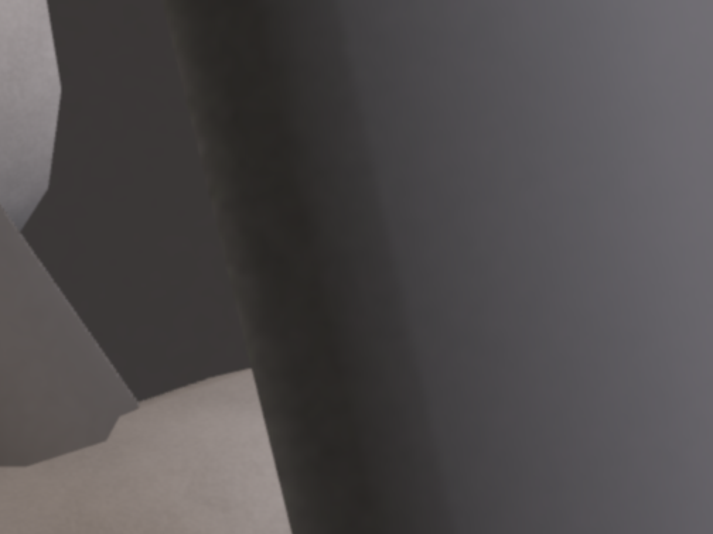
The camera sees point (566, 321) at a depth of 41.7 cm.
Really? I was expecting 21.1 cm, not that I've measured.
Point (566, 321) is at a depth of 41.7 cm.
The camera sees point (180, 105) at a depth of 144.1 cm.
